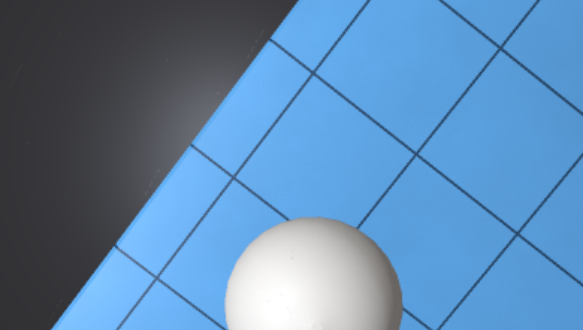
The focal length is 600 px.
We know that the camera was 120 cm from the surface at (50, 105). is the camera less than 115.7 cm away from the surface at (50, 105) No
